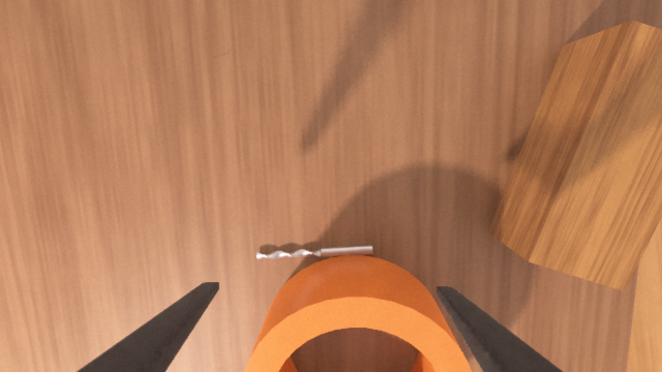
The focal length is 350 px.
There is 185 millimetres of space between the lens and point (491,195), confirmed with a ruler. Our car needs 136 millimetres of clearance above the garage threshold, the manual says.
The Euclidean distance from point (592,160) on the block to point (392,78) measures 93 millimetres.
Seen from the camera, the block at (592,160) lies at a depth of 140 millimetres.
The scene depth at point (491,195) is 185 millimetres.
